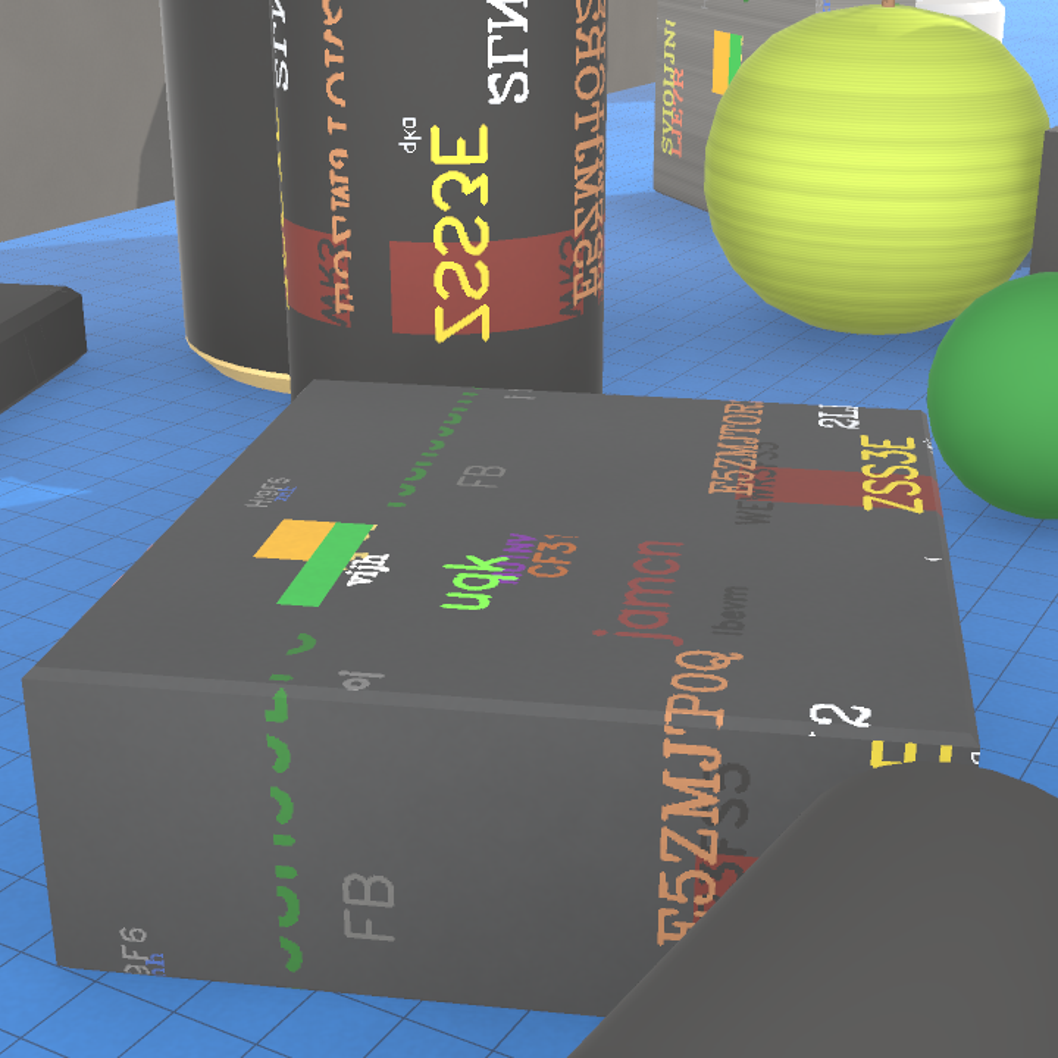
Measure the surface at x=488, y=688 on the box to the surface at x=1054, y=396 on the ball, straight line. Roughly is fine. 0.12 m
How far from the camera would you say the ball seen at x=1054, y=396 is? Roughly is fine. 0.24 m
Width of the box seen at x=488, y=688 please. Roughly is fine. 0.08 m
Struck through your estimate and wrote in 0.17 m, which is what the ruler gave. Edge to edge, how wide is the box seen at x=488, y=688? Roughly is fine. 0.17 m
